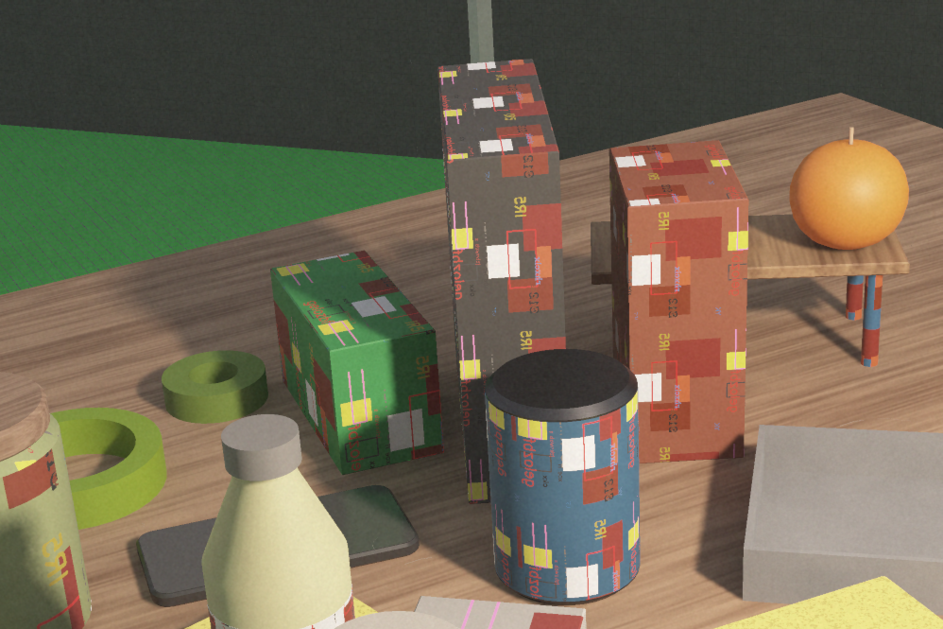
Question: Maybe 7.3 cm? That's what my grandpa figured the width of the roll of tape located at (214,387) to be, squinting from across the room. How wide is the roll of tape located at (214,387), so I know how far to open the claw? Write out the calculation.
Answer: Distance from the camera ≈ 107.9 cm
Opposite edges: (164, 393), (266, 380)
Span in pixels = sqrt((266 - 164)^2 + (393 - 380)^2) = 103 px
Focal length ≈ 1730 px
Real span = distance from the camera * span in pixels / focal length = 107.9 * 103 / 1730 = 6.4 cm
